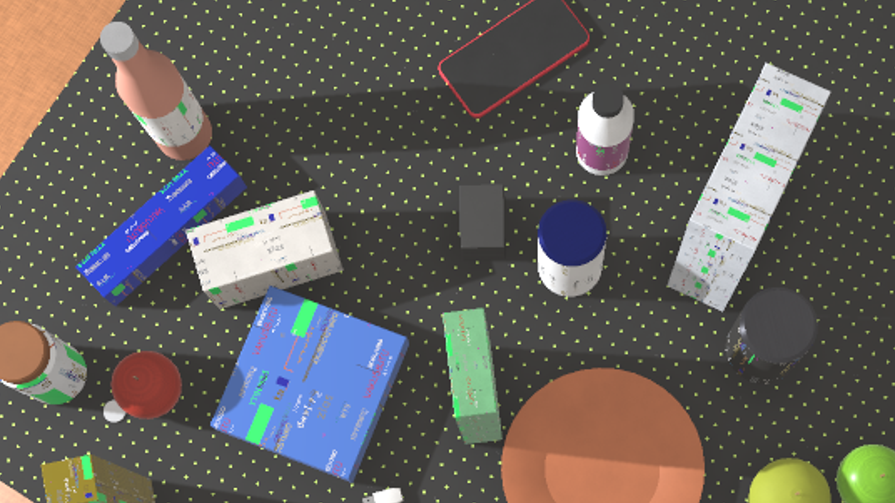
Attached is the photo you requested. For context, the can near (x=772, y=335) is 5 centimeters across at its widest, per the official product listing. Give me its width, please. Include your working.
True span = 5.0 cm (as stated)
Answer: 5.0 cm
